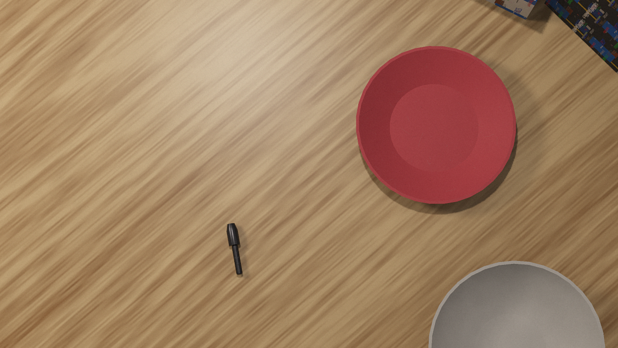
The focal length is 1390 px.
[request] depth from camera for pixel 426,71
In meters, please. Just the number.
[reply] 1.41
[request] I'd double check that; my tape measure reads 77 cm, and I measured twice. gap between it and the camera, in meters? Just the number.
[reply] 0.77
